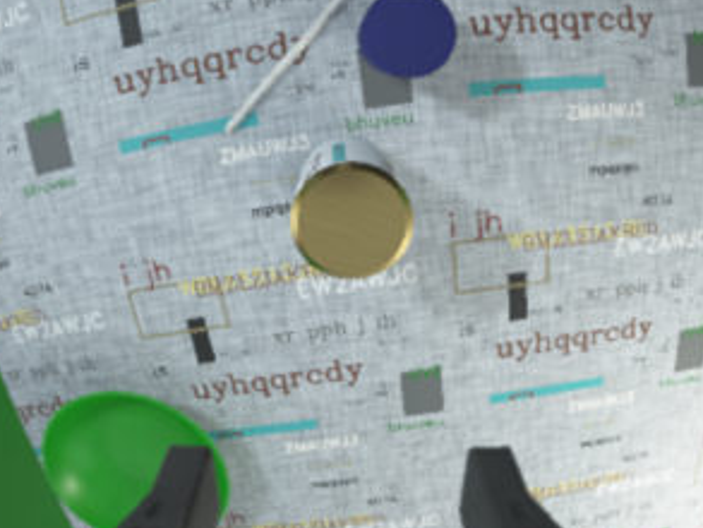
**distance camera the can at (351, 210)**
0.311 m

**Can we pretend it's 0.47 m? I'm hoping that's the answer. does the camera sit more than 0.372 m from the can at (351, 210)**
no

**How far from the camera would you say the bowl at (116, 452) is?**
0.497 m

